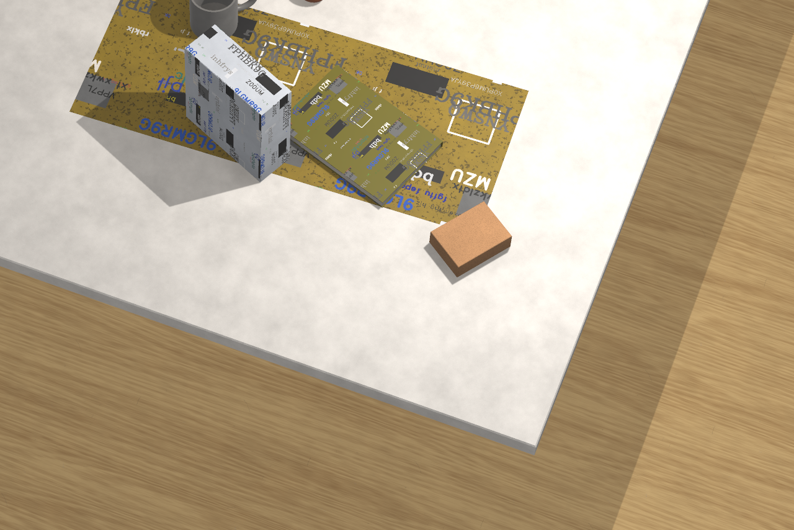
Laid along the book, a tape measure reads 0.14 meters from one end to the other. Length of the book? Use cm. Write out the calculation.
Physical size = 14.0 cm (given)
So the length is 14.0 cm.
